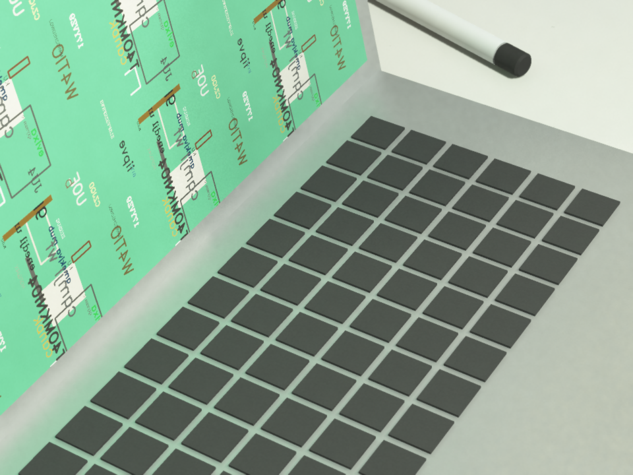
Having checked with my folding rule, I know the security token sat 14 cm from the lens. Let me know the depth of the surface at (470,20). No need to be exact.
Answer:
76 cm.
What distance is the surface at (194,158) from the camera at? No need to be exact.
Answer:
61 cm.
